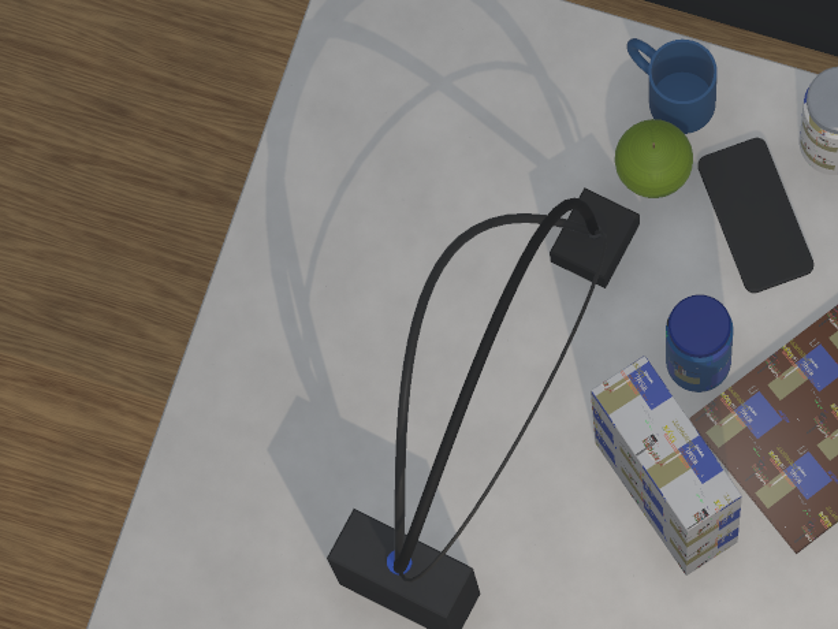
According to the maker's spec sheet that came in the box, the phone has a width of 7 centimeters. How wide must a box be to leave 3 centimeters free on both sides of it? 13 centimeters
